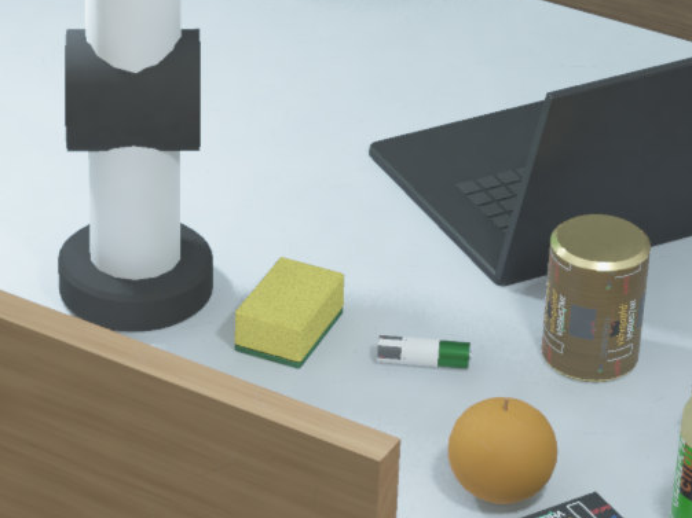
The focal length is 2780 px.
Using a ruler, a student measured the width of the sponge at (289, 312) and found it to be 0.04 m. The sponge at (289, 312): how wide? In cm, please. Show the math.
Actual size ≈ 4.0 cm (as stated)
Answer: 4.0 cm
